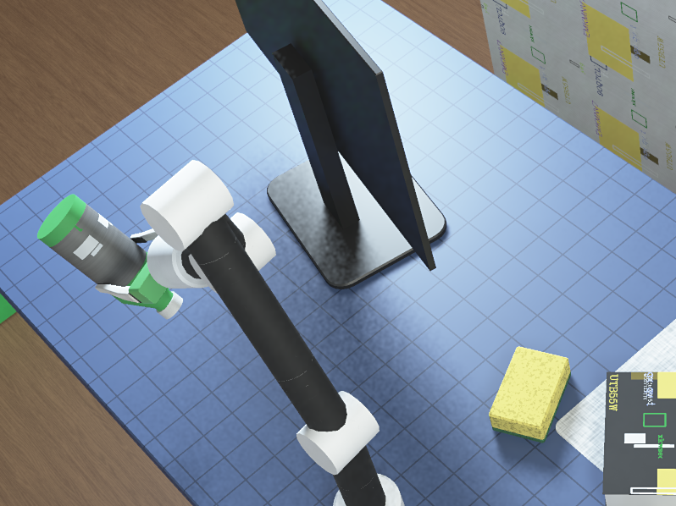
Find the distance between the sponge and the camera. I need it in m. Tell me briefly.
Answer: The depth is 1.6 m.
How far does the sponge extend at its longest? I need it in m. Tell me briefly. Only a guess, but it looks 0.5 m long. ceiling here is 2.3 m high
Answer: My estimate is 0.1 m.
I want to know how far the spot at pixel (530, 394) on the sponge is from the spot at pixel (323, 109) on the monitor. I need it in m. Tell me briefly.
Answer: Looks like 0.4 m.
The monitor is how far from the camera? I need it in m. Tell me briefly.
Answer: About 1.7 m from the camera.
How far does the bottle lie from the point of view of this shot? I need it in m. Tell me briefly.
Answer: I'd estimate 1.6 m.
